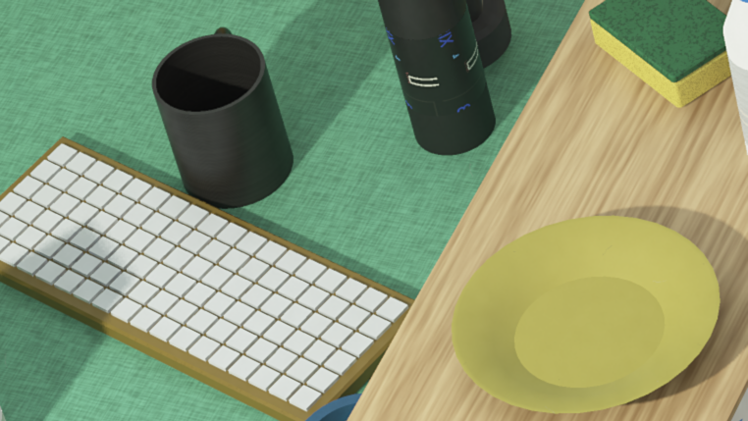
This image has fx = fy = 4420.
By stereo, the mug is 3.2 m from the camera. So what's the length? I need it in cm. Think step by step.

Depth ~ 320.0 cm, as given
Edge pixels: (196, 38), (250, 204)
Apparent size = sqrt((250 - 196)**2 + (204 - 38)**2) = 175 px
Actual size = depth * apparent size / focal length = 320.0 * 175 / 4420 = 12.7 cm
